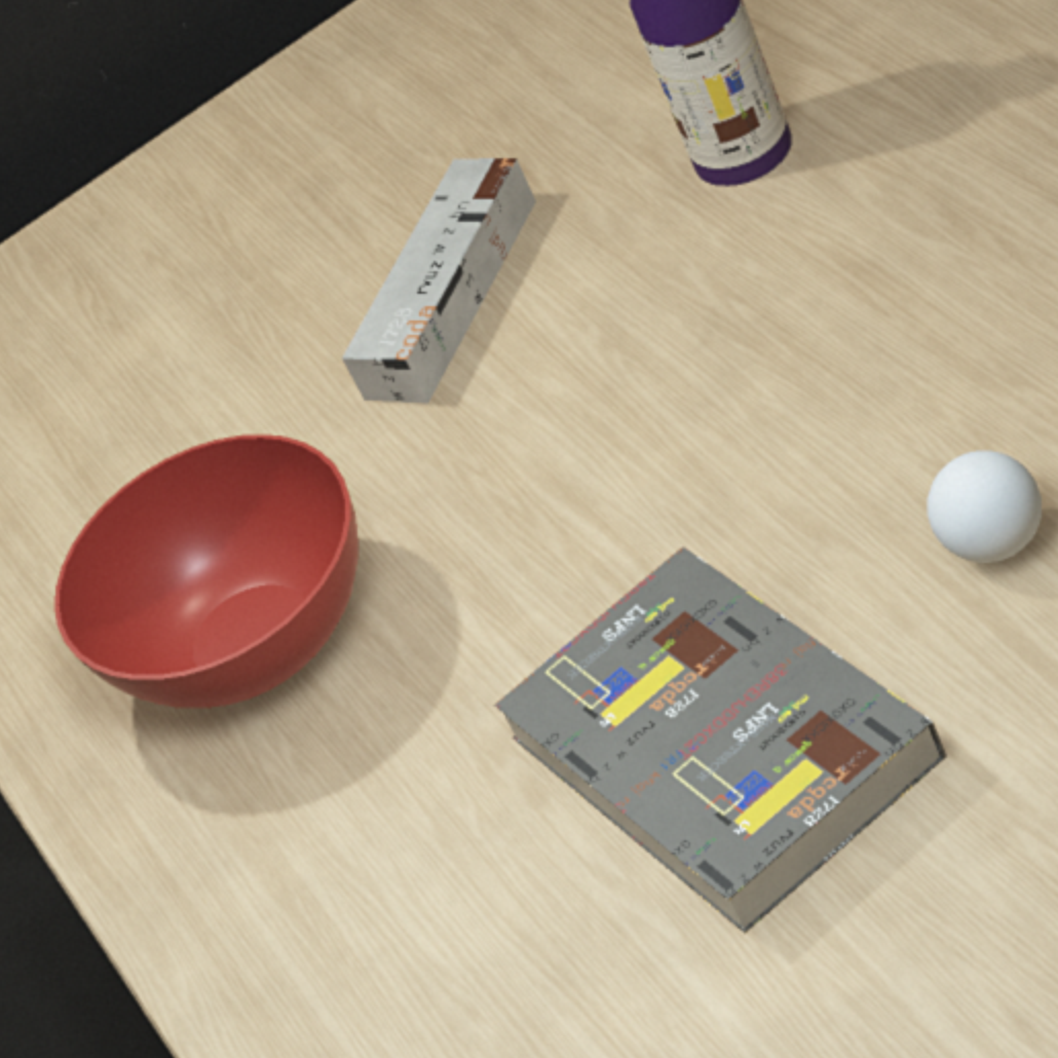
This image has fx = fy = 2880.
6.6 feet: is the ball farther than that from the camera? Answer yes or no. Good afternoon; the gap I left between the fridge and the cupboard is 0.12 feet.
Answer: no
